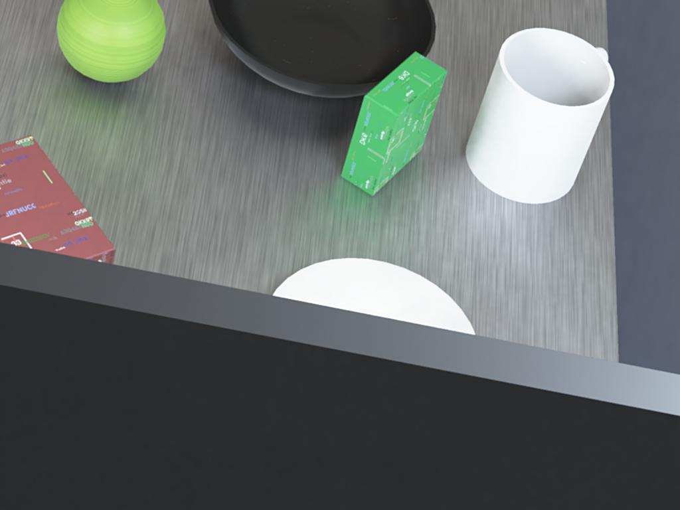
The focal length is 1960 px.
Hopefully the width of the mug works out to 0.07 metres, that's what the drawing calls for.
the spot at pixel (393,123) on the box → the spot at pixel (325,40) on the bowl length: 0.18 metres
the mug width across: 0.09 metres
